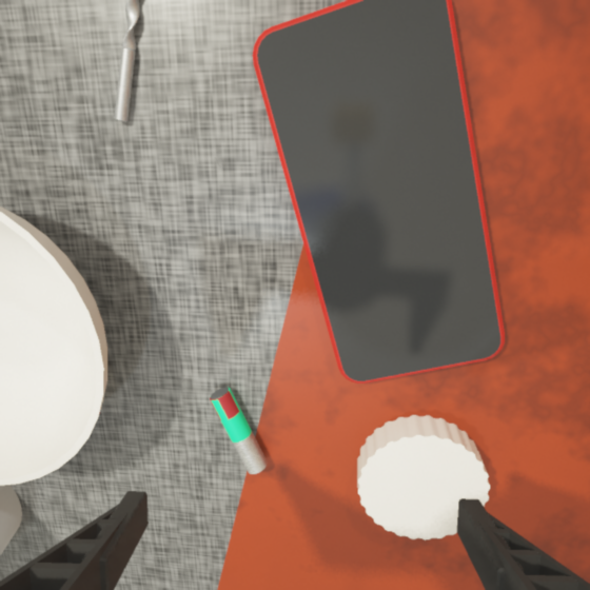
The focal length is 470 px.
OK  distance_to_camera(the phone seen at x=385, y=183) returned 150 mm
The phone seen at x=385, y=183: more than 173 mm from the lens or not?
No.
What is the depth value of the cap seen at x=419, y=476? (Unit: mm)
The camera is 178 mm from the cap seen at x=419, y=476.
